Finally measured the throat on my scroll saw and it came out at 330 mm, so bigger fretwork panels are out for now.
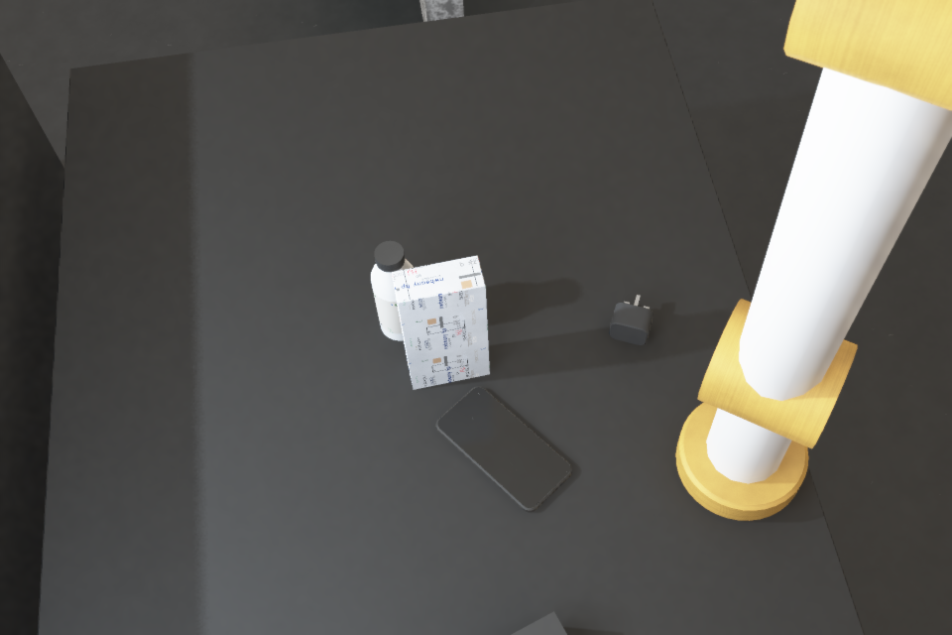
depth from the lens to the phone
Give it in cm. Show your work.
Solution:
Actual span: about 6.8 cm
Edge pixels: (482, 472), (525, 424)
Apparent span = sqrt((525 - 482)^2 + (472 - 424)^2) = 64 px
Focal length: about 1100 px
Distance = focal length * actual span / apparent span = 1100 * 6.8 / 64 = 116.9 cm
